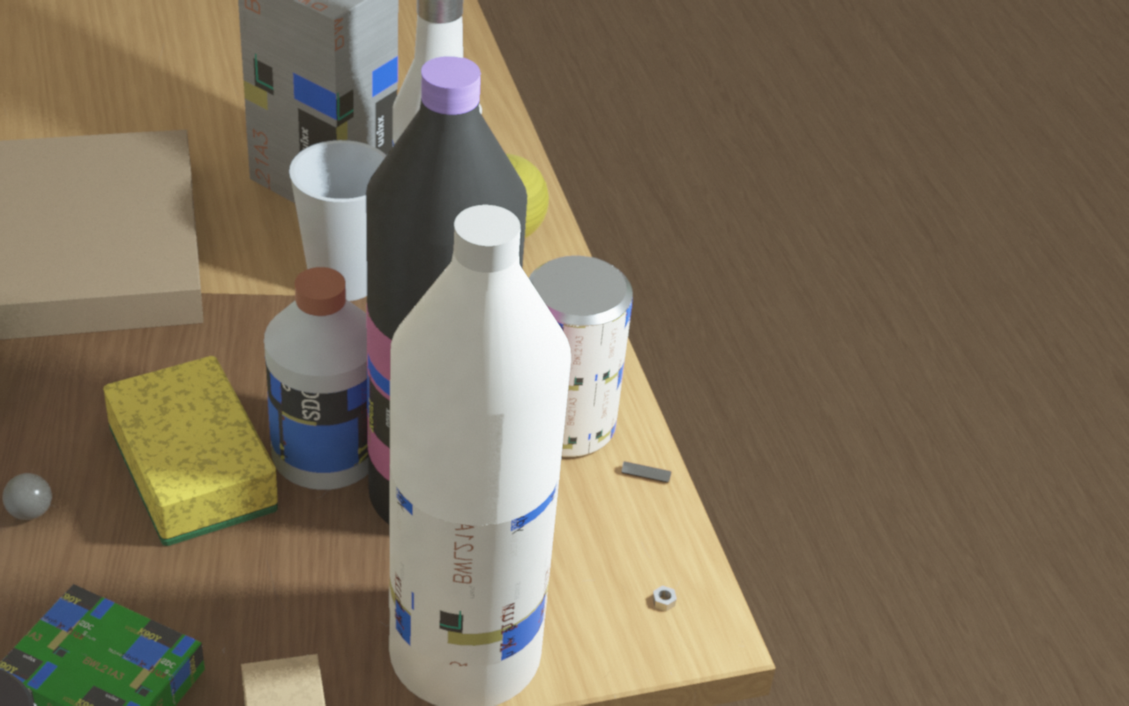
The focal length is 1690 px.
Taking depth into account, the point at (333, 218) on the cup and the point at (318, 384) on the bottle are 6.9 in apart.
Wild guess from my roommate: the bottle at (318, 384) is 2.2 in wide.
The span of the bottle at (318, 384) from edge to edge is 2.4 in.
